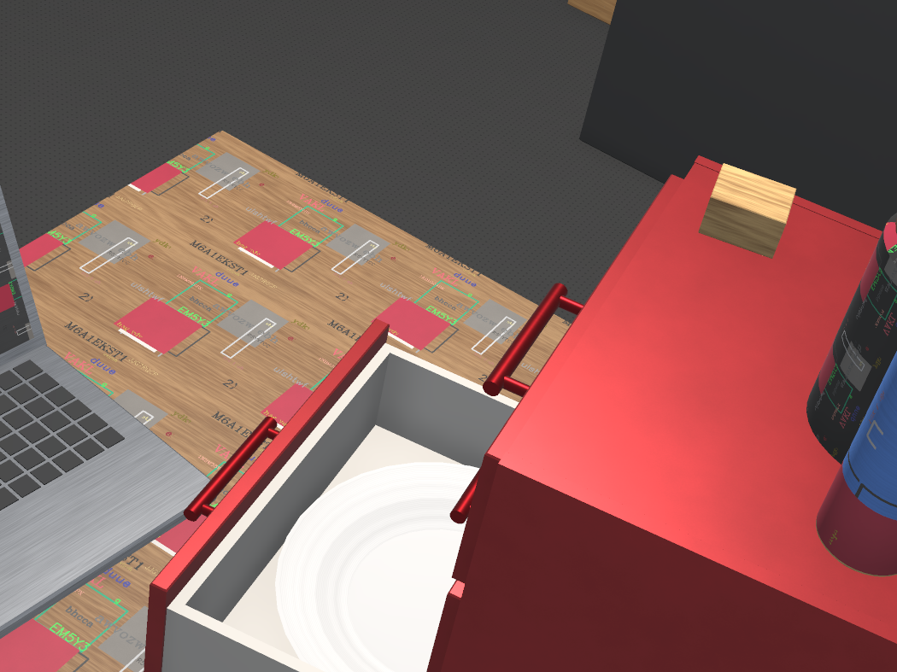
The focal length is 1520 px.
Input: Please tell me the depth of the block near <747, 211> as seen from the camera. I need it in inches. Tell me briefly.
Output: That's 36.5 inches.
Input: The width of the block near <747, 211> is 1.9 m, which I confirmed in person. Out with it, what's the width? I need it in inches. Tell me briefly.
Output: 1.9 m can't be right. It looks like about 1.9 inches.
